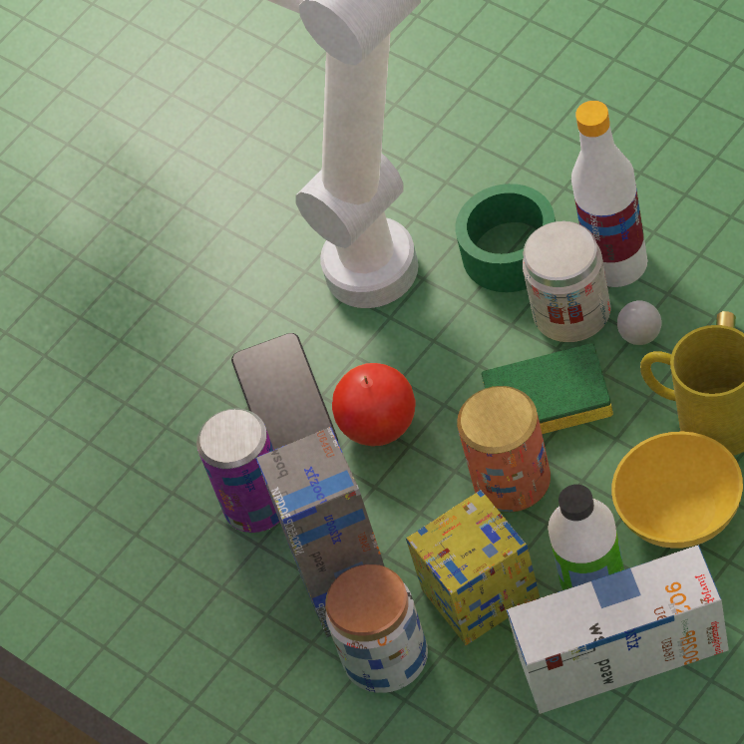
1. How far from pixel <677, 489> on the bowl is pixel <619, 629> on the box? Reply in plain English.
~0.22 meters
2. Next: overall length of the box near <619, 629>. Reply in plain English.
0.18 meters.
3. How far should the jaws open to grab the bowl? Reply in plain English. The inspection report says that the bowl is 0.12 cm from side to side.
0.12 cm can't be right. It looks like about 0.12 meters.
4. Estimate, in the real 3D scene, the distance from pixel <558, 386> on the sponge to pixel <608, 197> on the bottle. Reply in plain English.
Looks like 0.19 meters.
